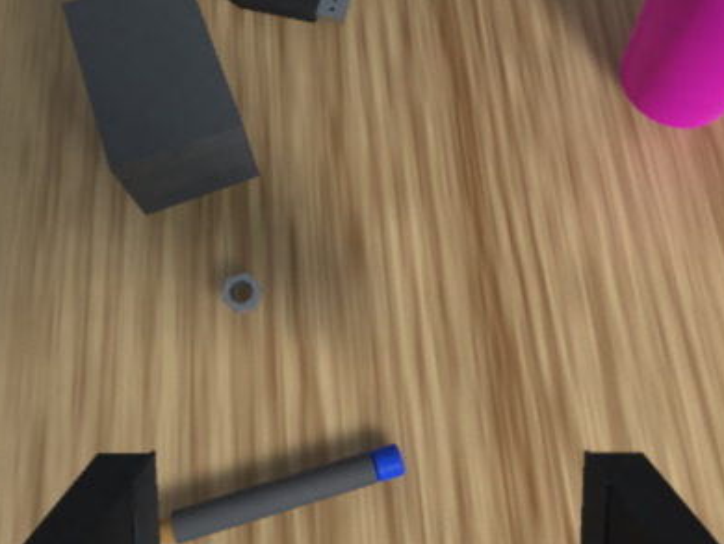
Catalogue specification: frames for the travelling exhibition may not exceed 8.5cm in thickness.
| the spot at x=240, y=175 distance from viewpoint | 26.7cm |
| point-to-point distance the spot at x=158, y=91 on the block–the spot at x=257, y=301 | 8cm |
